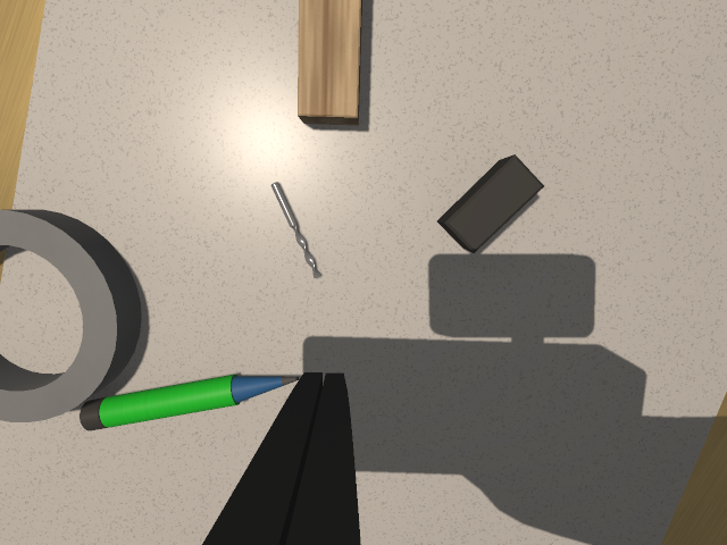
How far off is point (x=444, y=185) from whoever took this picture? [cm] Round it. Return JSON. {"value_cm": 23}
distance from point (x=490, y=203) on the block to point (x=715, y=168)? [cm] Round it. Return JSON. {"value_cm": 13}
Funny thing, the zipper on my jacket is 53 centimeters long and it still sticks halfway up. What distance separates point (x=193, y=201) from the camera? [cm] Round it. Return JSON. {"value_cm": 24}
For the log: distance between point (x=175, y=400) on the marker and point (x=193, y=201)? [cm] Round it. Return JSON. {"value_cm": 11}
